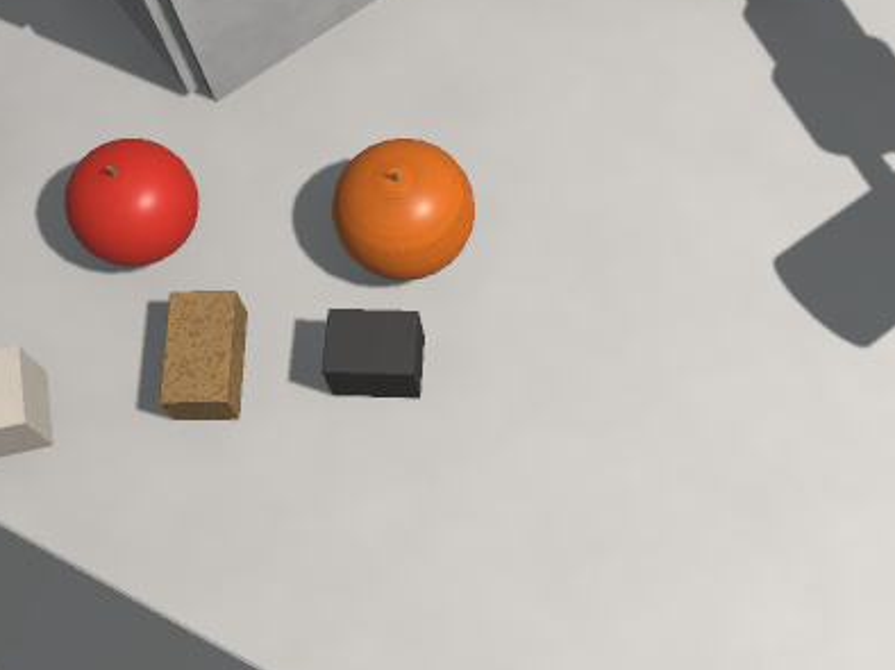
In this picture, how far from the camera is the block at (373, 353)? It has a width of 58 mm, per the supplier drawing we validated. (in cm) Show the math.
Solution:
Actual span ~ 5.8 cm (as stated)
Endpoints: (323, 353), (423, 353)
Span in the image = 423 - 323 = 100 px
Focal length ~ 1360 px
Depth = focal length * actual span / span in the image = 1360 * 5.8 / 100 = 78.9 cm
